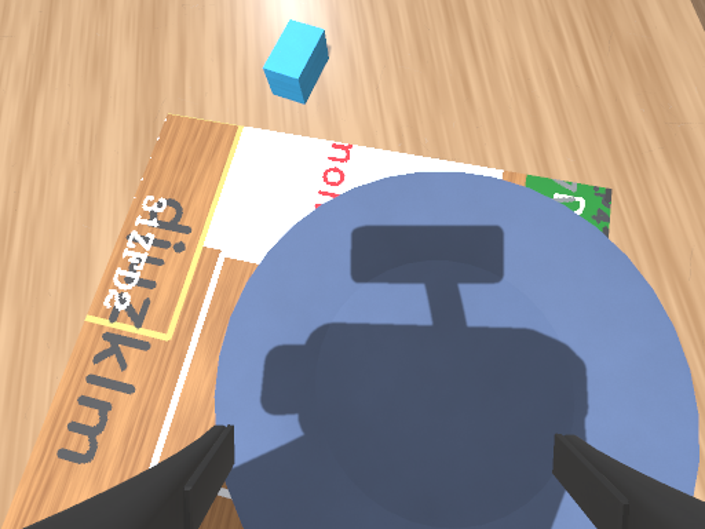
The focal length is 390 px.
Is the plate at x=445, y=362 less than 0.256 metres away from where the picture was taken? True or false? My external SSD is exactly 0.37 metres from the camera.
True

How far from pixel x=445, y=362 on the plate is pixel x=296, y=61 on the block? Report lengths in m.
0.203

